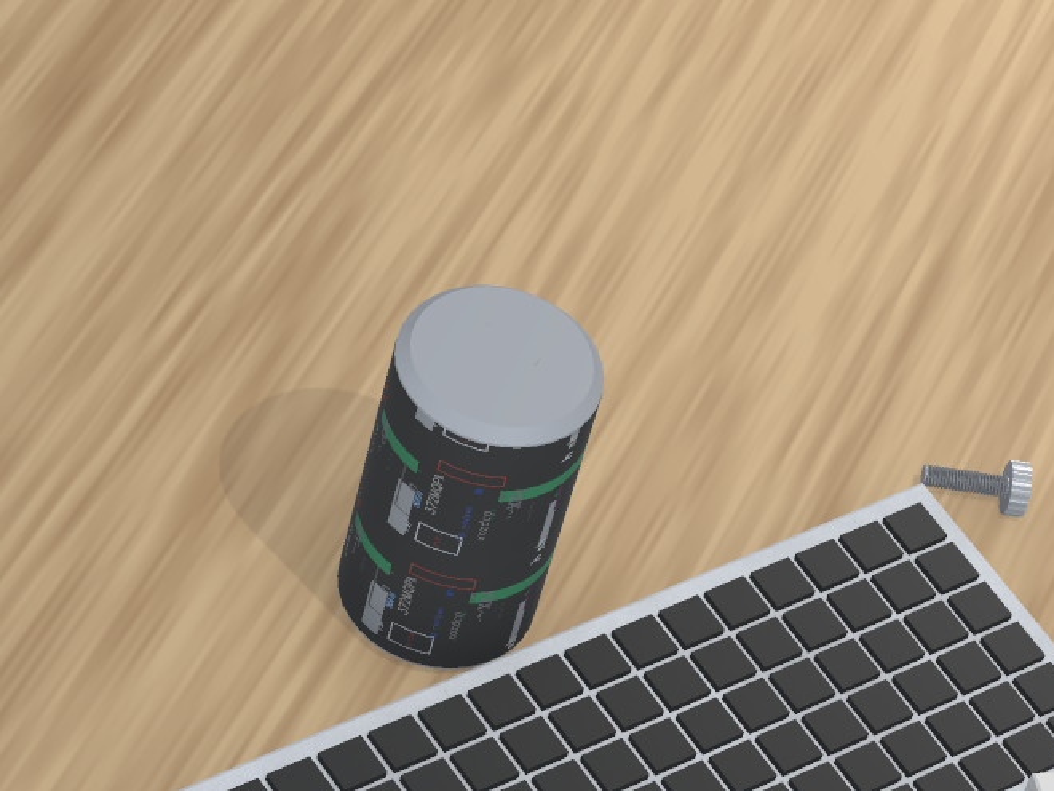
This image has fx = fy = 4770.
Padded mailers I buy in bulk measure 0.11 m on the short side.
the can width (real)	0.07 m
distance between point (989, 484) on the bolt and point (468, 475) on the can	0.24 m
